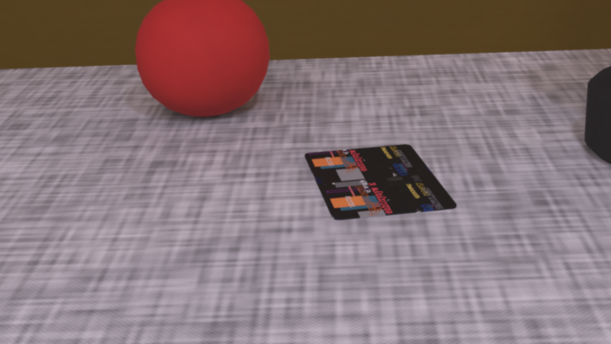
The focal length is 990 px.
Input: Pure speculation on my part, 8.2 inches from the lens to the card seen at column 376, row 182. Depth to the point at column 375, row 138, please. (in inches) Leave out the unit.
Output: 20.2
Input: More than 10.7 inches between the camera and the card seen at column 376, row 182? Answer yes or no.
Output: Yes.
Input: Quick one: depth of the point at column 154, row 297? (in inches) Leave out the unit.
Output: 14
